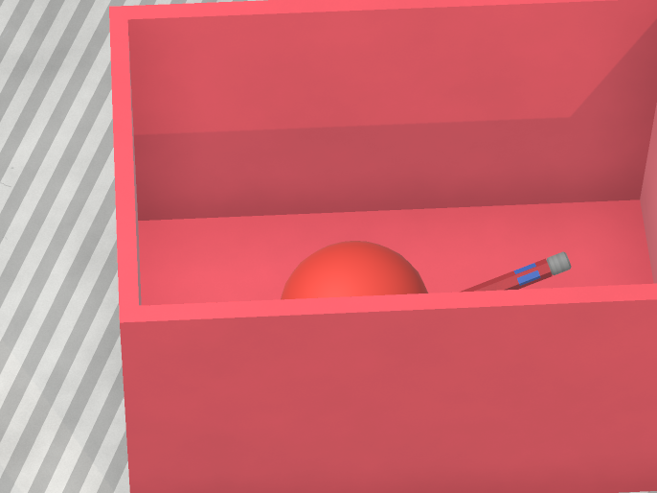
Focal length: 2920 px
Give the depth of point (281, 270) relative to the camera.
1.61 metres
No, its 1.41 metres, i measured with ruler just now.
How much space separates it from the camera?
1.41 metres
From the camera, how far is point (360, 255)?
1.33 metres
